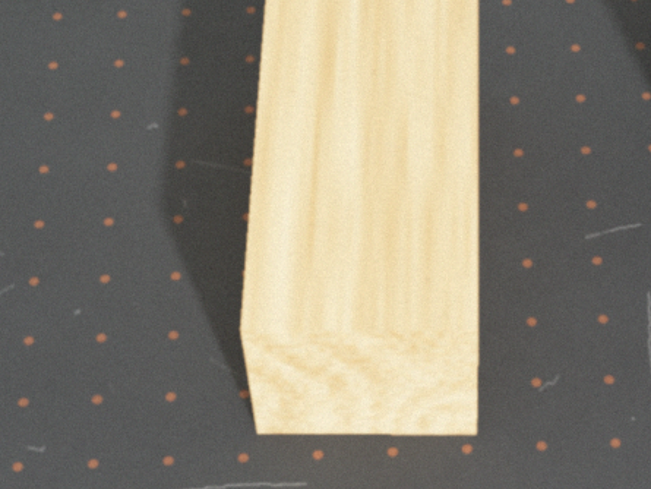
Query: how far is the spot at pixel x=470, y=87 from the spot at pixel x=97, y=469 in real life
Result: Estimated: 103 millimeters.
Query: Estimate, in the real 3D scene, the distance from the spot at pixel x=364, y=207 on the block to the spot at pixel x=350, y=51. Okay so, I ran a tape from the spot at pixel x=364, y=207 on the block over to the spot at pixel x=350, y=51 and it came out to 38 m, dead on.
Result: Roughly 38 millimeters. The 38 m figure must have the wrong number or unit.
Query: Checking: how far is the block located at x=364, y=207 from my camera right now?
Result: About 382 millimeters.
